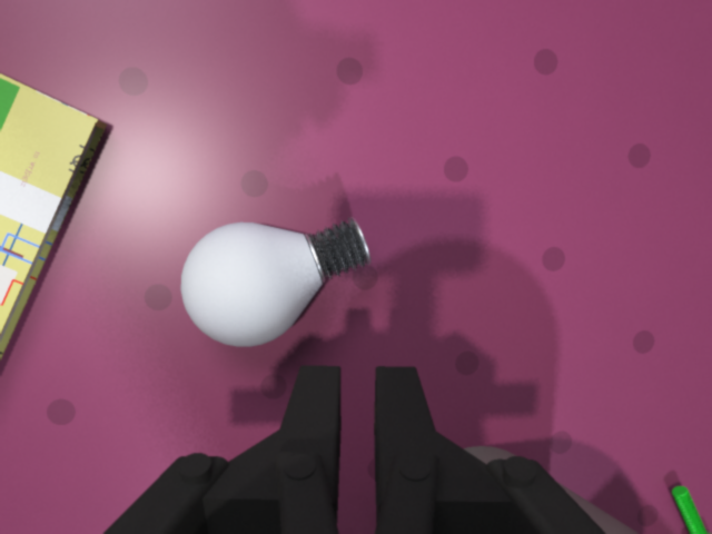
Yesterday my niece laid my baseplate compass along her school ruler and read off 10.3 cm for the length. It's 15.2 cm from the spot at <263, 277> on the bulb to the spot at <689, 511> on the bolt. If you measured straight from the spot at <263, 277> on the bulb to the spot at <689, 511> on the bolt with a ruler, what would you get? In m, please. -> It's 0.152 m, as stated.
